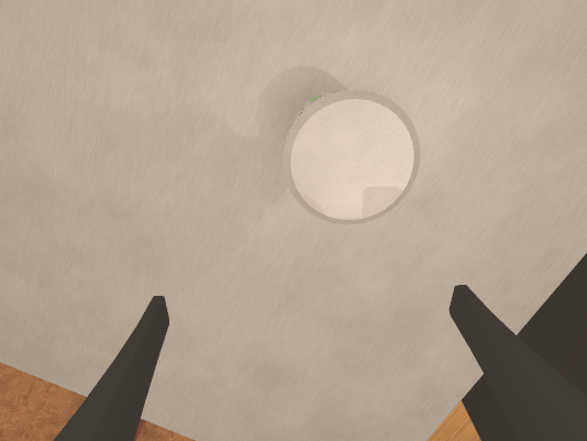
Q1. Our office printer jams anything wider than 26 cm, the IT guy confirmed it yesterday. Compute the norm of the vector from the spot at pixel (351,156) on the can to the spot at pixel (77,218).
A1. About 27.1 cm, straight-line.

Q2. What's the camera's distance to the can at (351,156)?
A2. Approximately 17 cm.

